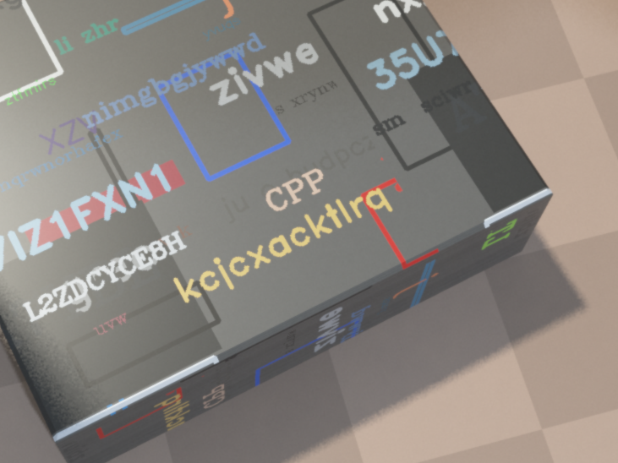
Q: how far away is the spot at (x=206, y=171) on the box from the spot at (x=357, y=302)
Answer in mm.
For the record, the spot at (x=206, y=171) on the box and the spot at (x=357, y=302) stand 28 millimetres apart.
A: 28
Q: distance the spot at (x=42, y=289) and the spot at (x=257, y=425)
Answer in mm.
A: 40
